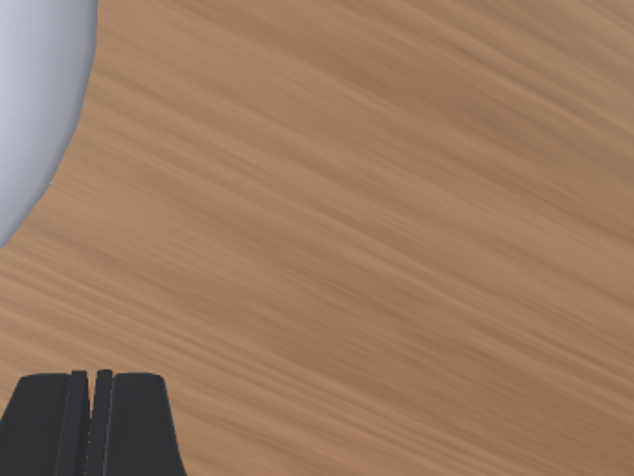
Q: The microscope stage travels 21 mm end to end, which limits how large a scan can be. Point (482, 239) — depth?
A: 357 mm
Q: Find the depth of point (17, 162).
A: 305 mm
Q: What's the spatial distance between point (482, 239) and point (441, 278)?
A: 19 mm
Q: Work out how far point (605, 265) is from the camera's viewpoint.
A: 369 mm
